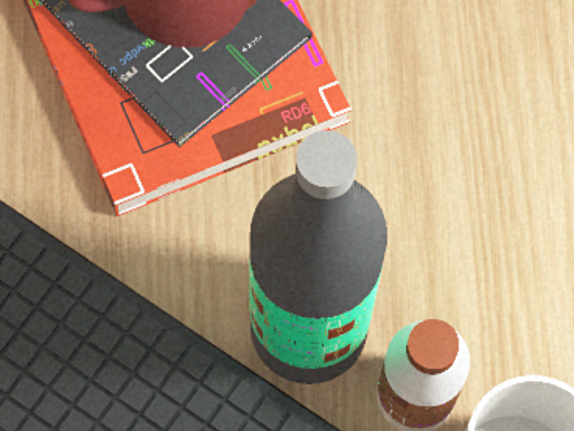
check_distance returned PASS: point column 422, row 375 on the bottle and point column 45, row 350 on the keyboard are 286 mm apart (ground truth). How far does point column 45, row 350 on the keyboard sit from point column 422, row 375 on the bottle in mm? 286 mm.
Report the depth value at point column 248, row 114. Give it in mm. 1373 mm.
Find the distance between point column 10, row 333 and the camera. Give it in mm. 1318 mm.
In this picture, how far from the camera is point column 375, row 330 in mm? 1344 mm.
